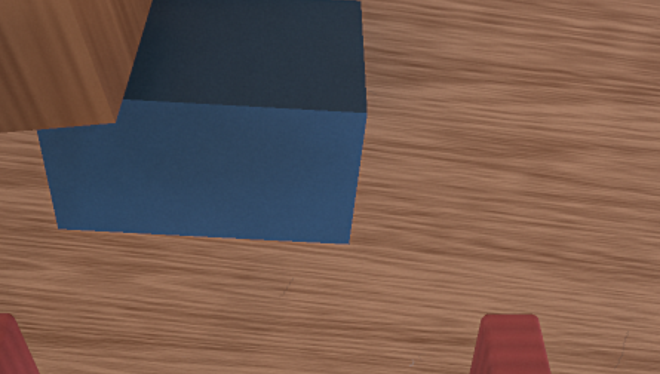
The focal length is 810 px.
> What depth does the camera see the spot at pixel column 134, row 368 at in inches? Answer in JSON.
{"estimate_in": 9.5}
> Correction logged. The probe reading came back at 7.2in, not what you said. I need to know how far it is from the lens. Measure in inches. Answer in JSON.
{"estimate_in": 7.2}
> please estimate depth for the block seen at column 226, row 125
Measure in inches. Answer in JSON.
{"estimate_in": 3.9}
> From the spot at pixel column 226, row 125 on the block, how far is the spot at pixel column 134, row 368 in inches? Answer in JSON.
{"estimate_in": 4}
